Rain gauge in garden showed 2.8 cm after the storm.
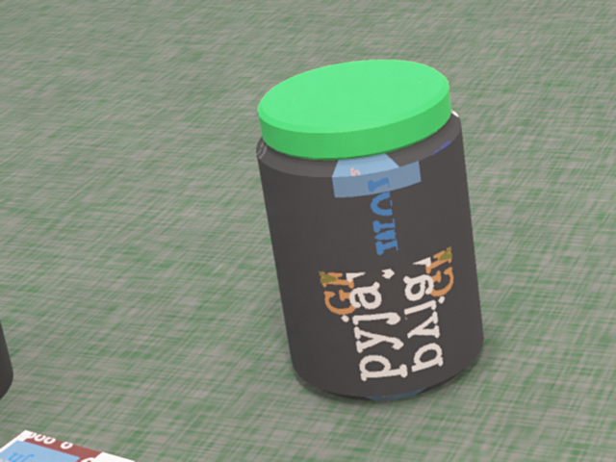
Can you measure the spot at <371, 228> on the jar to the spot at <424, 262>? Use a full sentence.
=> In the real scene, the spot at <371, 228> on the jar and the spot at <424, 262> are separated by 3 cm, point to point.
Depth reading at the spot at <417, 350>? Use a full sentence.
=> The depth of the spot at <417, 350> is 65.1 cm.
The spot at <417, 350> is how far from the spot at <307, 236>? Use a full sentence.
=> The spot at <307, 236> and the spot at <417, 350> are 7 cm apart.
